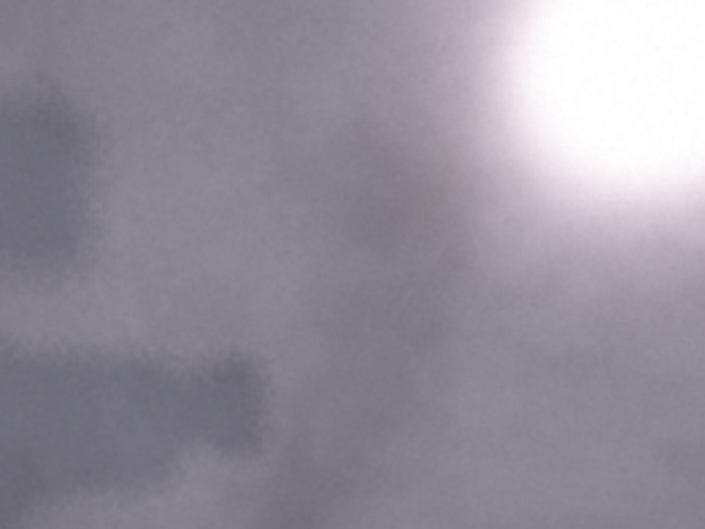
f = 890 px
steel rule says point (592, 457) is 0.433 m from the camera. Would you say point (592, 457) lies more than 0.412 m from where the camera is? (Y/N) Y
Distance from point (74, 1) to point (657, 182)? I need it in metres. 0.278
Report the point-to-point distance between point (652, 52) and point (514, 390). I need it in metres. 0.162
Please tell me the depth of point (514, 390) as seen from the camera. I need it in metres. 0.43
